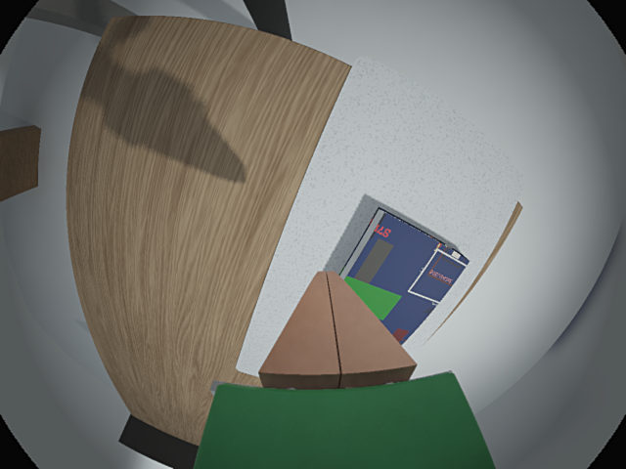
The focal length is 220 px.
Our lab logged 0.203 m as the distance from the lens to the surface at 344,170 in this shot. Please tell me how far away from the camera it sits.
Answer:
0.203 m
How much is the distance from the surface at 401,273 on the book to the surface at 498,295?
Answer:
1.509 m
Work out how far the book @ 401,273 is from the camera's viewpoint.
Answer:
0.223 m
